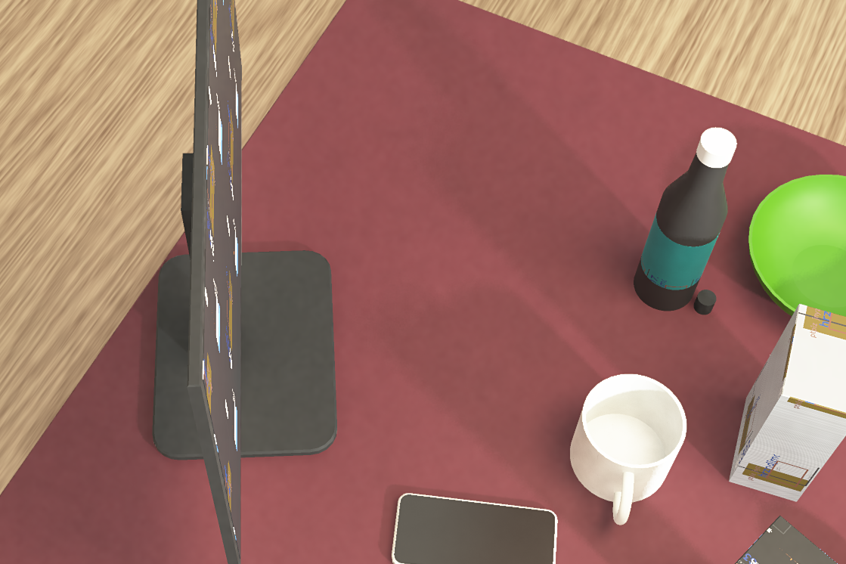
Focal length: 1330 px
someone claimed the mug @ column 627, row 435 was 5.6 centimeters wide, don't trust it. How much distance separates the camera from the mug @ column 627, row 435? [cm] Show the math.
Physical size: about 11.4 cm
Edges: (582, 483), (671, 392)
Size in the image = sqrt((671 - 582)^2 + (483 - 392)^2) = 127 px
Distance = focal length * physical size / size in the image = 1330 * 11.4 / 127 = 119.4 cm
